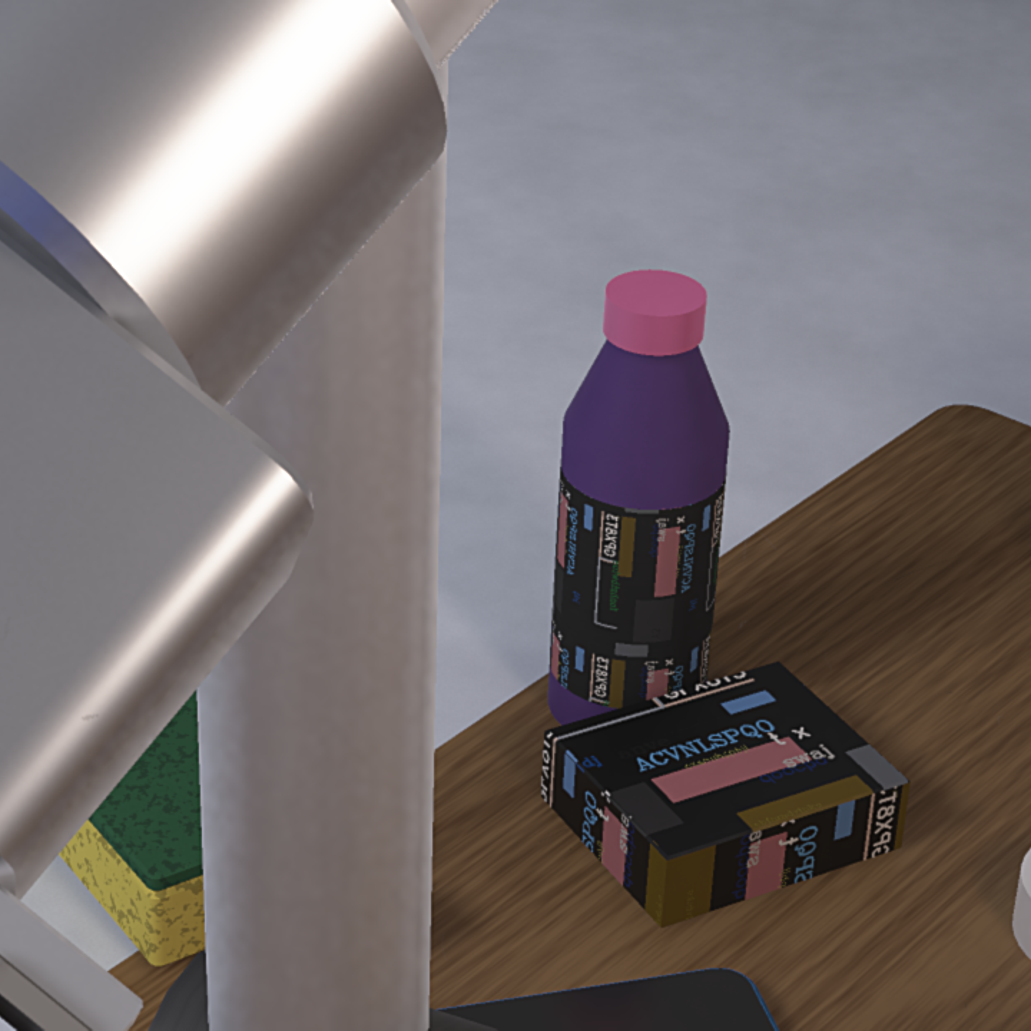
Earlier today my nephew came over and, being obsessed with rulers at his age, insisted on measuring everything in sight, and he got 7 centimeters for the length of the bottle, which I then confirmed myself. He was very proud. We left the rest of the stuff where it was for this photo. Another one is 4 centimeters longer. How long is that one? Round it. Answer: 11 centimeters
